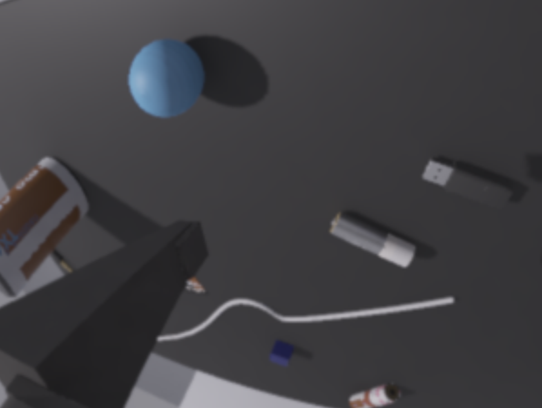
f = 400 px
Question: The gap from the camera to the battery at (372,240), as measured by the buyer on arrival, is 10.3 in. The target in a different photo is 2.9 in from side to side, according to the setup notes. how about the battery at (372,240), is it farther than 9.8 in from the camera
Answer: yes

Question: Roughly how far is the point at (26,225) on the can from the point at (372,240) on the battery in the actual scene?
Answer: The Euclidean distance from the point at (26,225) on the can to the point at (372,240) on the battery measures 12.7 in.

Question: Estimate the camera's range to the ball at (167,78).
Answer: The range from the camera to the ball at (167,78) is 8.2 in.

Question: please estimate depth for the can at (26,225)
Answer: The can at (26,225) sits 13.8 in from the camera.

